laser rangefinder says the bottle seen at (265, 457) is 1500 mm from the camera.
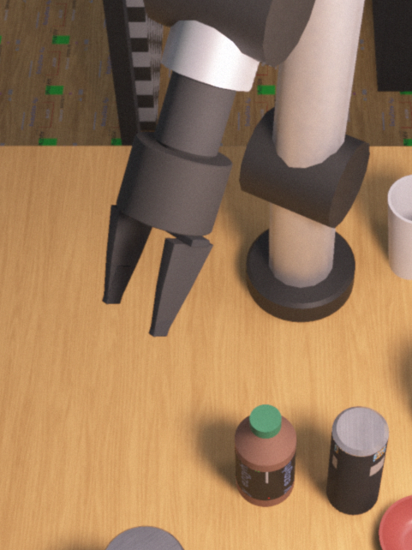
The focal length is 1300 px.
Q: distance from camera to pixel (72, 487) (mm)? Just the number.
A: 1618
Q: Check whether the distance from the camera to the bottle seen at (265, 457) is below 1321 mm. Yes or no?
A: no
